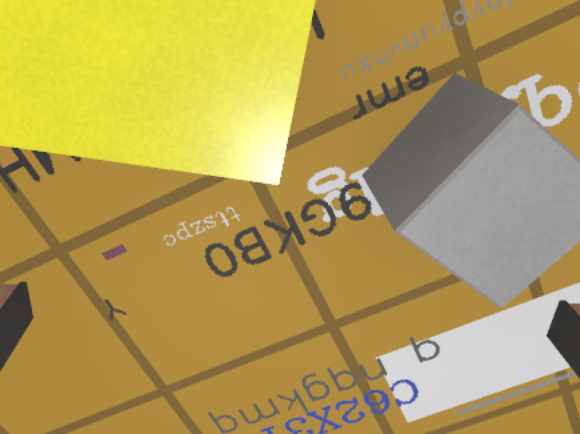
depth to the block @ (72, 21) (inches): 2.7
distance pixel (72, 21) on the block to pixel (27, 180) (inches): 1.7
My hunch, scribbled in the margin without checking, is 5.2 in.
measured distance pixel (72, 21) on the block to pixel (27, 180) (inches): 1.7
